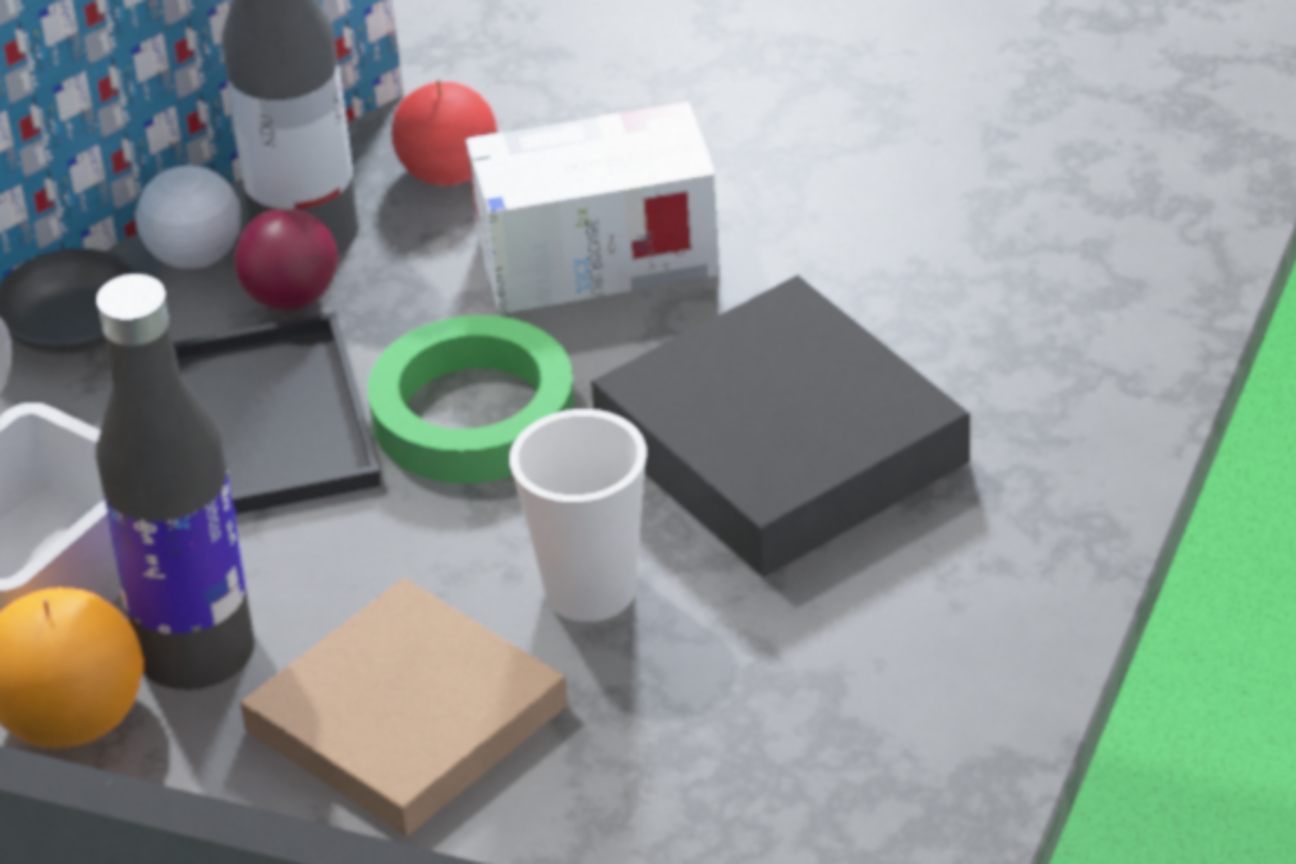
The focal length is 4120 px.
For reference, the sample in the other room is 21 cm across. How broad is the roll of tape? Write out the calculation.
Depth ≈ 217.6 cm
Edge pixels: (371, 409), (571, 389)
Size in the image = √((571 - 371)² + (409 - 389)²) = 201 px
Actual size = depth × size in the image / focal length = 217.6 × 201 / 4120 = 10.6 cm
